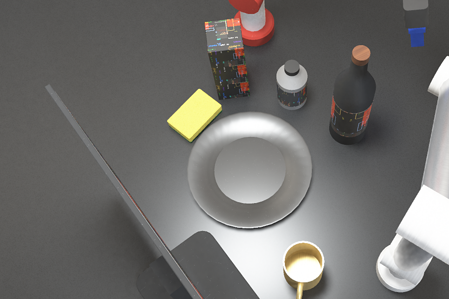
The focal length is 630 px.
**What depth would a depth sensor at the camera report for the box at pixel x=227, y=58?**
roughly 120 centimeters

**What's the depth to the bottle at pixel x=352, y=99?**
roughly 112.7 centimeters

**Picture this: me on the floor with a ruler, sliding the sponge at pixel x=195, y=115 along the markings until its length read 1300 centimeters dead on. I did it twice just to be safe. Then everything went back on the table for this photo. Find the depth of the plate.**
roughly 127.8 centimeters

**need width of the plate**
roughly 24.9 centimeters

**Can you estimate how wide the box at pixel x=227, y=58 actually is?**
roughly 6.7 centimeters

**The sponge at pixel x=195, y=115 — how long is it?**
It looks closer to 10.2 centimeters, so I'd double-check that 1300 centimeters.

